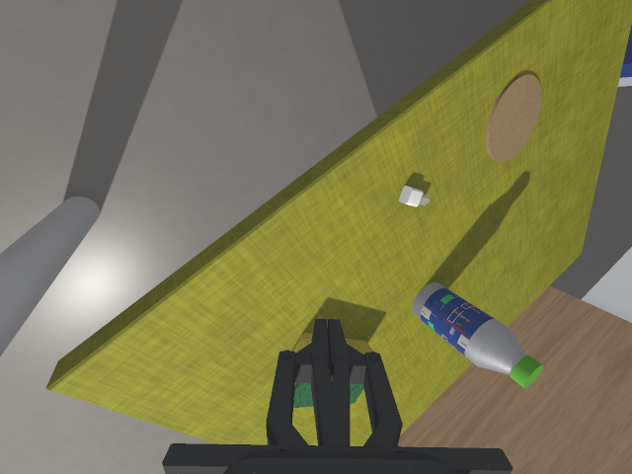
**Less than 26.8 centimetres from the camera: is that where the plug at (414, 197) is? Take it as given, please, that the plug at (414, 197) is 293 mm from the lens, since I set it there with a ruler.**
no

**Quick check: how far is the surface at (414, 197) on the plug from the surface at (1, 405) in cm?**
170.4 centimetres

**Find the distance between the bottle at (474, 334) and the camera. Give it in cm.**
32.5 centimetres.

